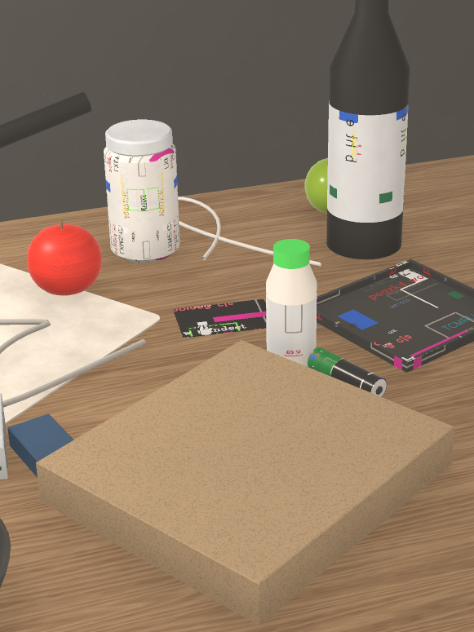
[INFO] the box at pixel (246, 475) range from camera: 0.89 m
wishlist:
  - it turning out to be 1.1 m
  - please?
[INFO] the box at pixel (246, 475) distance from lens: 0.89 m
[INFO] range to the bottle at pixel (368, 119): 1.19 m
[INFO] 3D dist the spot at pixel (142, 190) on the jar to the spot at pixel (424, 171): 0.39 m
